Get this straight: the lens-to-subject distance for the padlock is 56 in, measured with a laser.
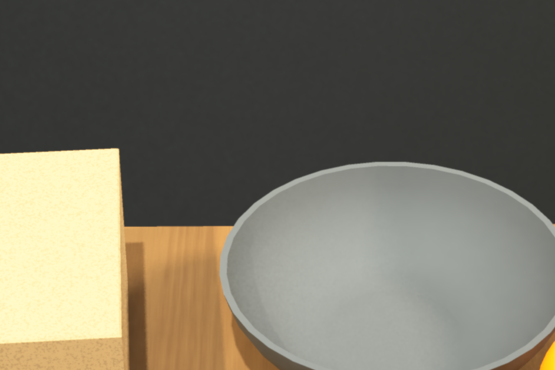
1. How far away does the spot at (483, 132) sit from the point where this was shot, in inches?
47.8
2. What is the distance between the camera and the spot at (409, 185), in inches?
35
